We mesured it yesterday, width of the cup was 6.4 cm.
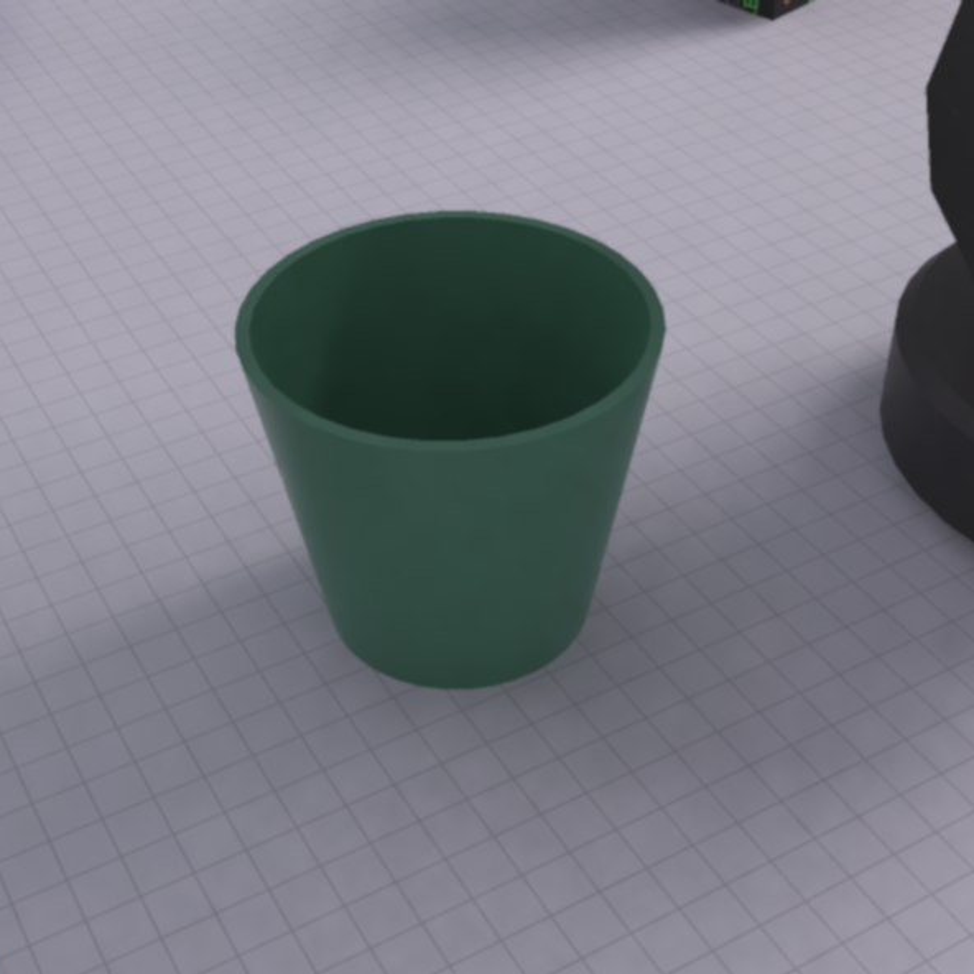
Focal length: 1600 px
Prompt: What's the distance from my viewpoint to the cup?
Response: 30.5 cm

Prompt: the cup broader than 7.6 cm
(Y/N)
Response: N

